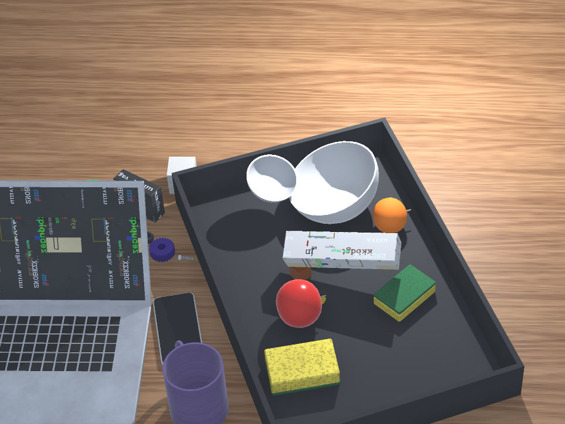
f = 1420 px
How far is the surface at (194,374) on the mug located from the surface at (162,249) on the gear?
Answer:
0.29 metres.
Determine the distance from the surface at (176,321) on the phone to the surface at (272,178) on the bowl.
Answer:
0.32 metres.
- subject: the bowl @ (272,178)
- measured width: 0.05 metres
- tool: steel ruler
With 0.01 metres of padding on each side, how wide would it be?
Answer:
0.07 metres.
